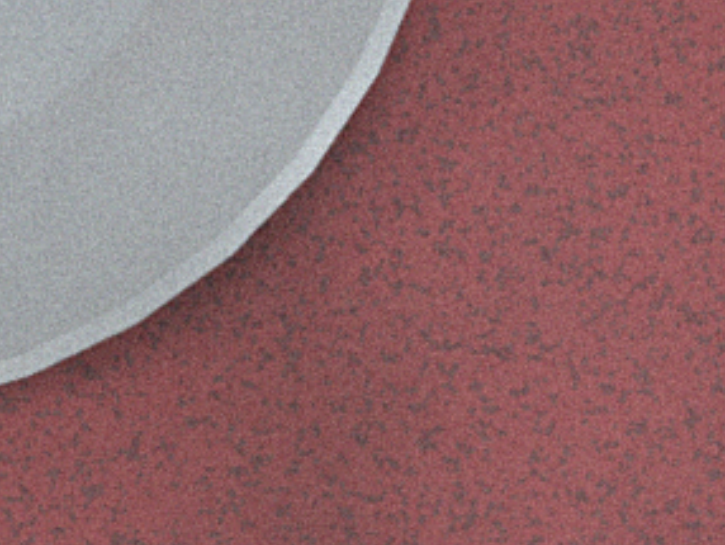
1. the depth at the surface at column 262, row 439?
roughly 14.9 centimeters
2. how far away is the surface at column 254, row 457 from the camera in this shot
roughly 14.8 centimeters
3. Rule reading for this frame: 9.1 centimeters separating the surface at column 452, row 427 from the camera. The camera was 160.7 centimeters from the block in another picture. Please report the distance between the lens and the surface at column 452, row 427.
9.1 centimeters
